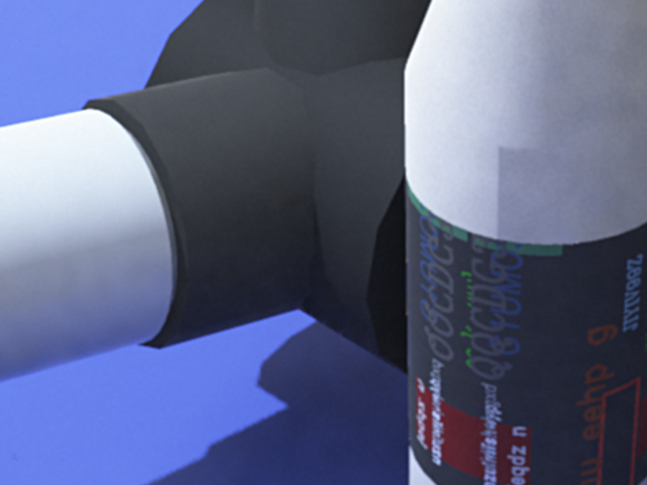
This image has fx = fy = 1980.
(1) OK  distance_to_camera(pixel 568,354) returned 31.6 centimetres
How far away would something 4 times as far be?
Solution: 126.4 centimetres
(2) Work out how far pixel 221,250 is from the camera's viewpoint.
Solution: 34.7 centimetres
